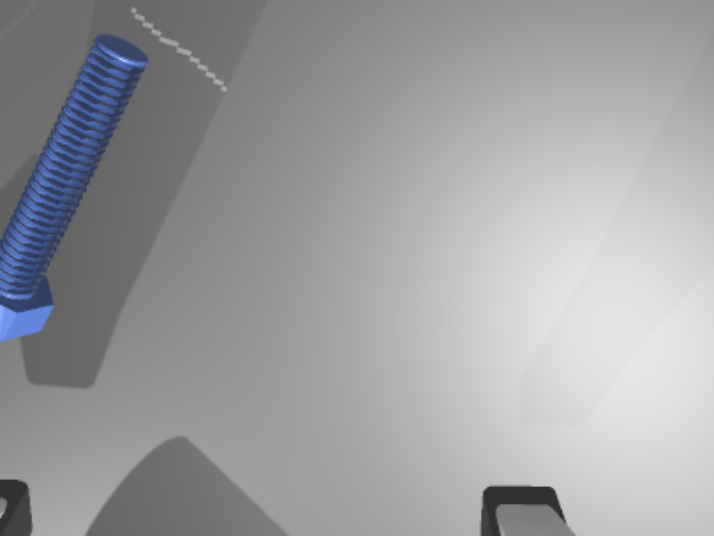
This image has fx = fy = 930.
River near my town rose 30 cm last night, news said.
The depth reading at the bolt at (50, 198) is 9.9 cm.
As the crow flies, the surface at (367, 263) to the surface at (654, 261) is 3.3 cm.
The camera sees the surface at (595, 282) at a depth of 10.9 cm.
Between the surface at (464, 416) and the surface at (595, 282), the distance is 2.4 cm.
